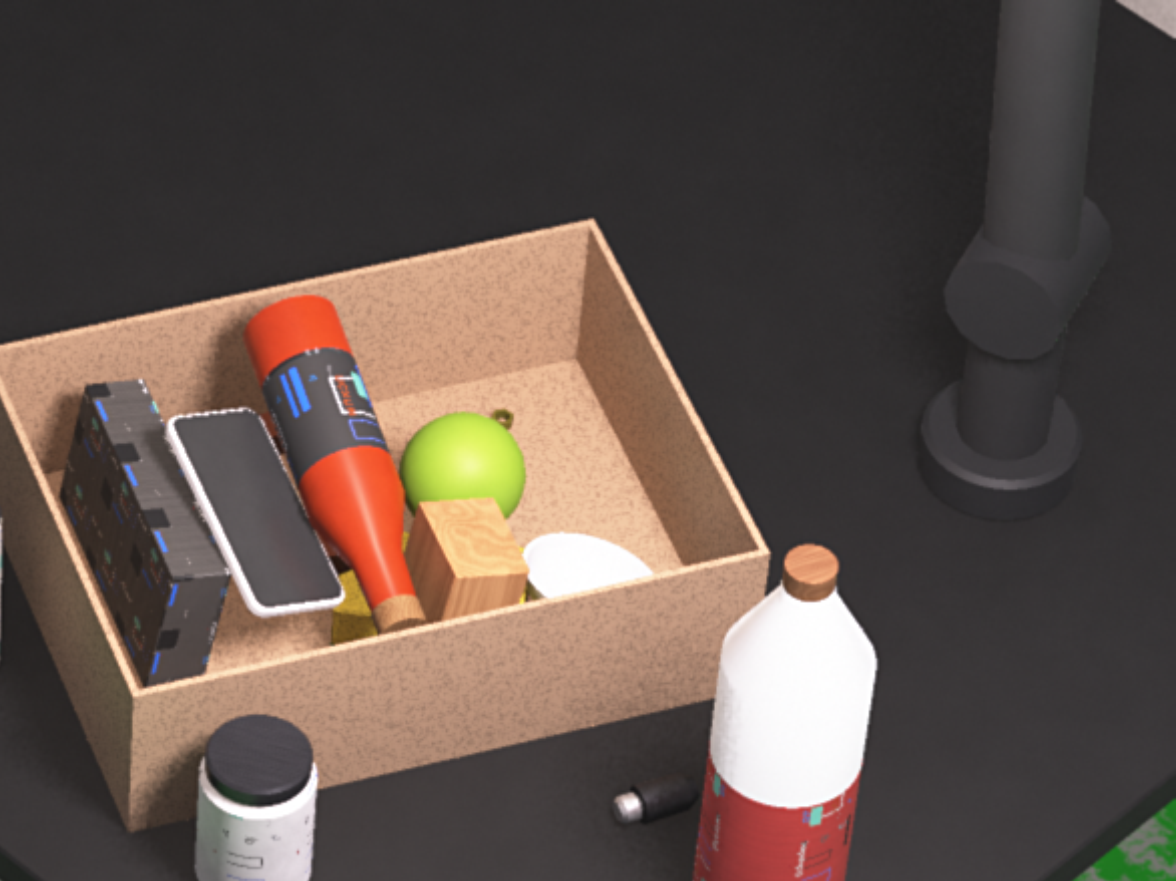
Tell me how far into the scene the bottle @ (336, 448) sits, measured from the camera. 4.44 m.
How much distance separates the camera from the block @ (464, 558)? 4.42 m.
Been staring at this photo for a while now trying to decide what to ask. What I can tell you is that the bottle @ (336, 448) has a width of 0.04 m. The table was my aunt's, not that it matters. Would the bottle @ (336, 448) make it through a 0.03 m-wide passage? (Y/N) N.
